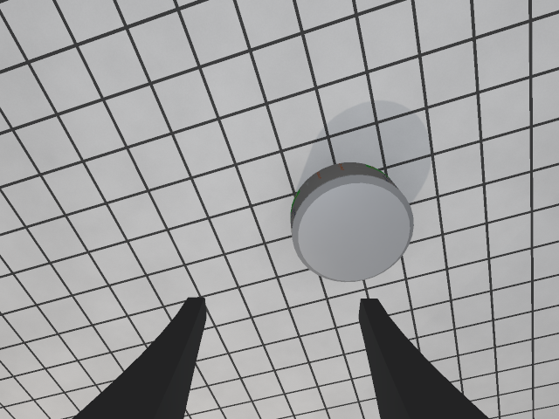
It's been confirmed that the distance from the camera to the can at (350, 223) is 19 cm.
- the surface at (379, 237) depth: 19 cm
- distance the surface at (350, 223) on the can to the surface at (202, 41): 12 cm
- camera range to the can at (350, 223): 19 cm
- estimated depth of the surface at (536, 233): 23 cm
